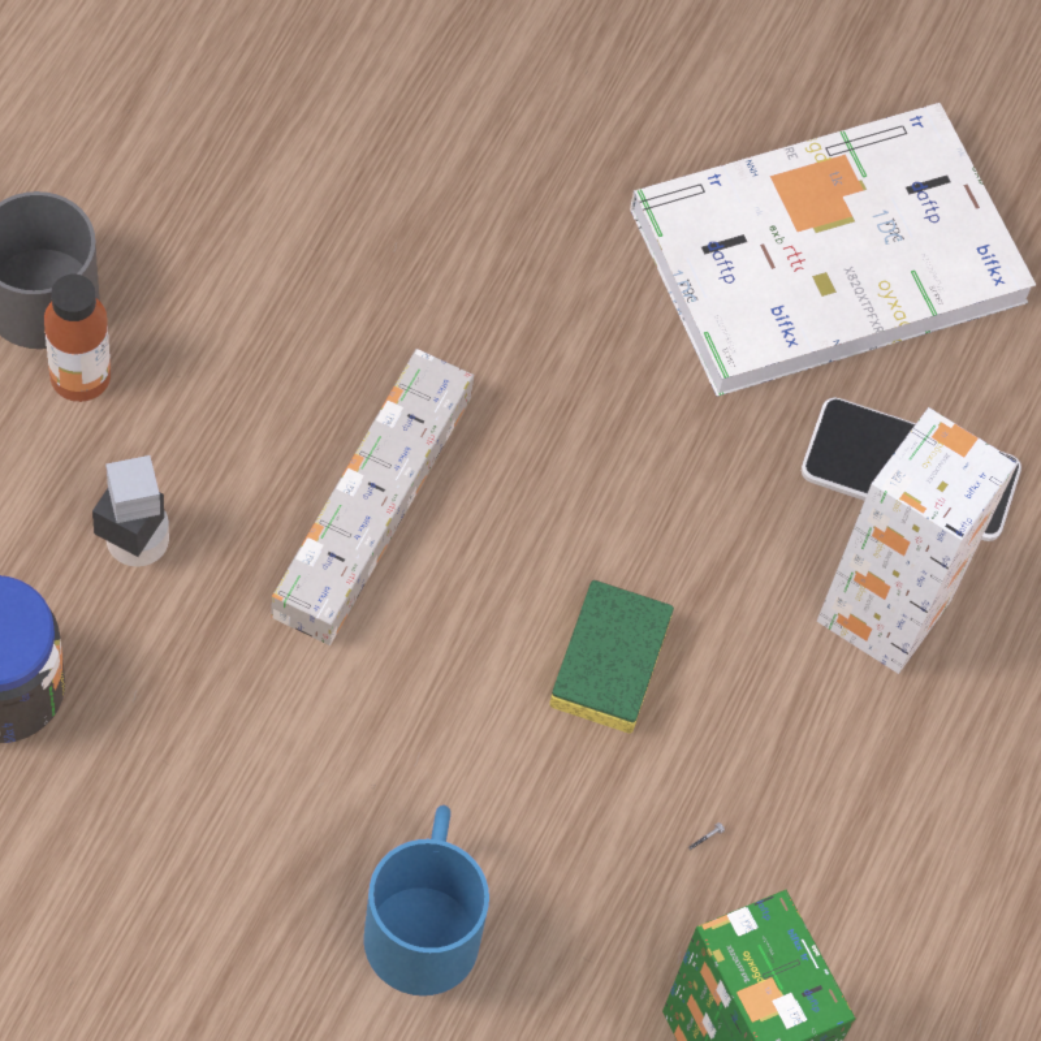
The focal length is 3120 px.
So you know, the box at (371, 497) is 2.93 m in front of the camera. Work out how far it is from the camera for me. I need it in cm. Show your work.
Distance from the camera = 293.0 cm (as stated)
No estimate is needed, so the answer is 293.0 cm.
